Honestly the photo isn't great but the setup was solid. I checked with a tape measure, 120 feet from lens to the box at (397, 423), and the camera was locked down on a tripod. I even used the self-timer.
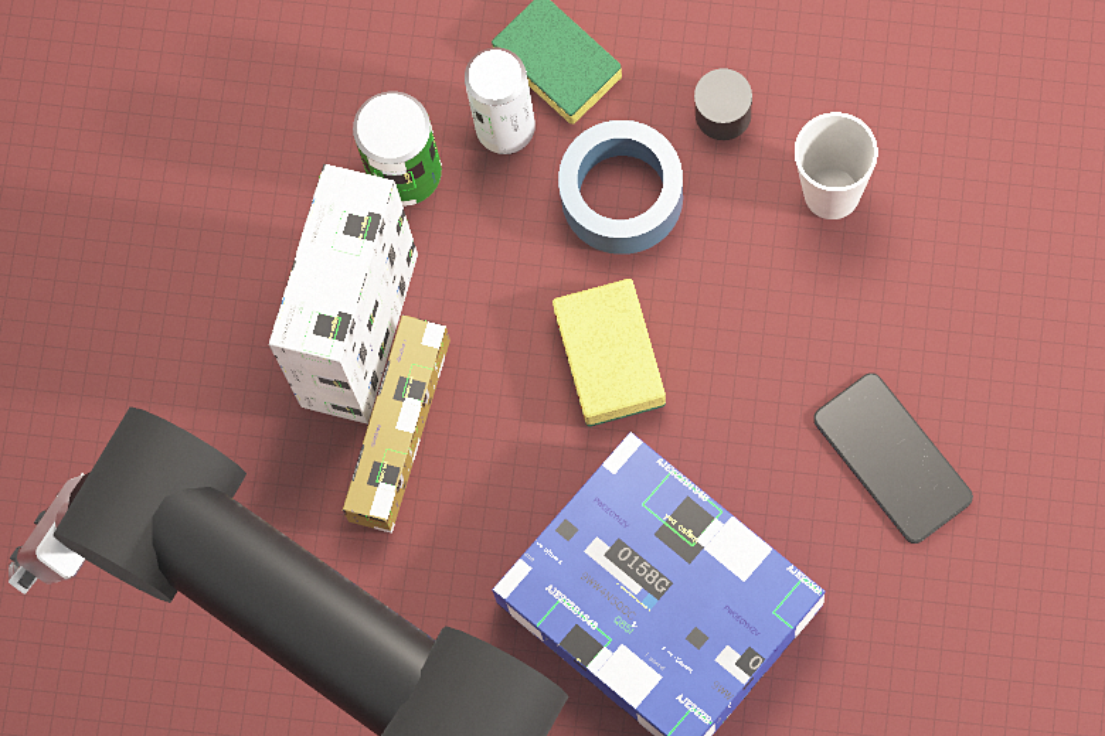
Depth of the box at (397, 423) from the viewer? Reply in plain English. It looks closer to 9 feet, so I'd double-check that 120 feet.
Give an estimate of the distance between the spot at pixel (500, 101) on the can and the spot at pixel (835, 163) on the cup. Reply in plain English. They're about 1 foot apart.
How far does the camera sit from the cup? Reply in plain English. The depth is 9.3 feet.
